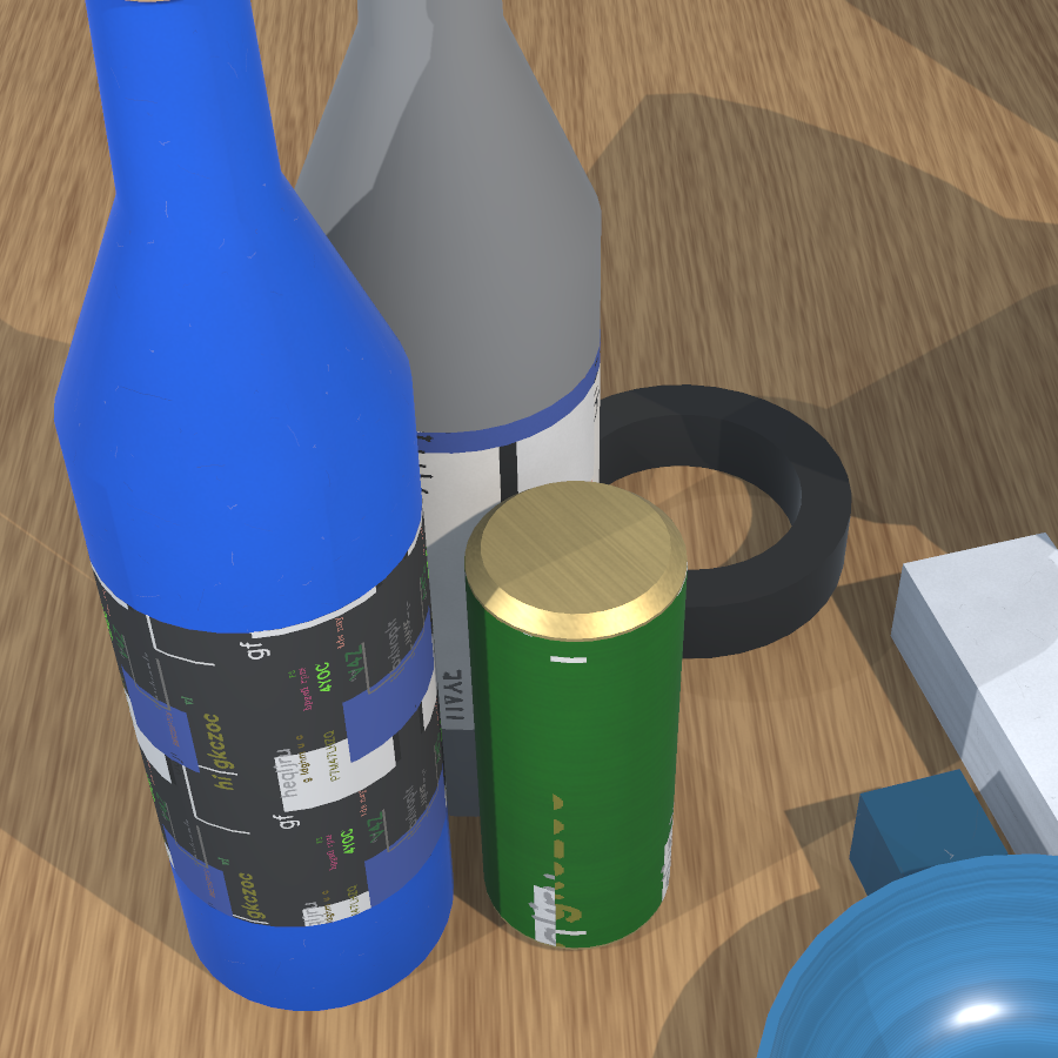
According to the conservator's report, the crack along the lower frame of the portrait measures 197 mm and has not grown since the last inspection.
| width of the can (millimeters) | 51 |
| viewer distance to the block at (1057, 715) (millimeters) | 525 |
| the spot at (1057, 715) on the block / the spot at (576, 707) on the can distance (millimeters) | 167 |
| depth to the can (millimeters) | 431 |
